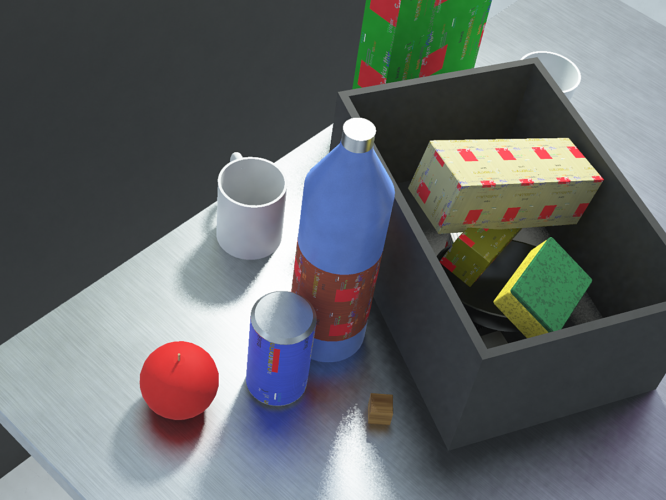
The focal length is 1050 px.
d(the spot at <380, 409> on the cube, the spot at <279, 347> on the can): 14.3 cm
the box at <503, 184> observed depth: 108.7 cm
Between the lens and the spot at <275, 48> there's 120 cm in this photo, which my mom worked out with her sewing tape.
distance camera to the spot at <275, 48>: 120 cm
